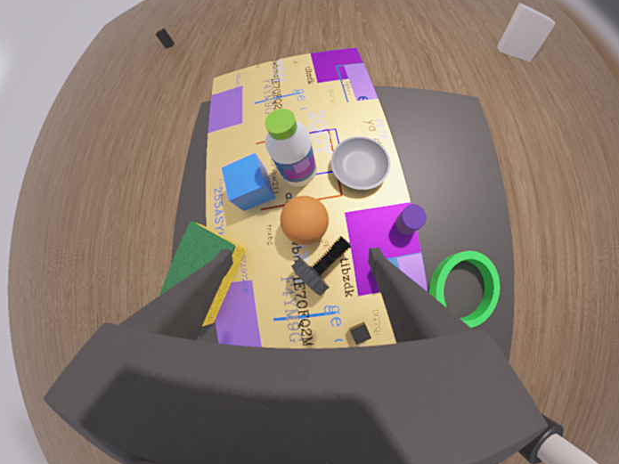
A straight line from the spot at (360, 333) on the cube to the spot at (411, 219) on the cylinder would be 14.1 centimetres long.
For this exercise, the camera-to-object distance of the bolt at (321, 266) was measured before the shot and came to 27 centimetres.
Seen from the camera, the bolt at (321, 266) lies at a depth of 27 centimetres.
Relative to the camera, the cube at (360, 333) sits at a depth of 25.9 centimetres.
